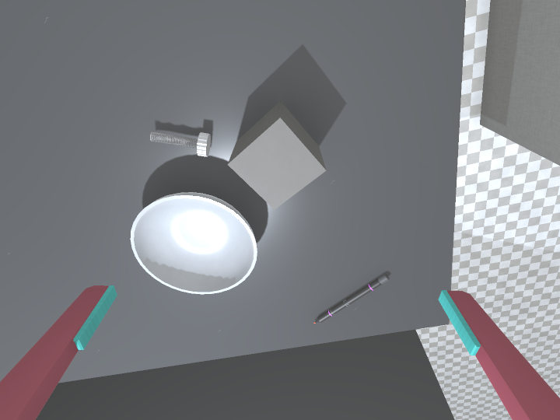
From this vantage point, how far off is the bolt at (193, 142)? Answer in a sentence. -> The depth is 250 mm.
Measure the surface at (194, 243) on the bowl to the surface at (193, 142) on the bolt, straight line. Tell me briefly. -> ~112 mm
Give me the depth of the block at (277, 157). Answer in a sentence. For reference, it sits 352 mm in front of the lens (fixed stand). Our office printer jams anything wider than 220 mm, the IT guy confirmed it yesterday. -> The depth is 352 mm.
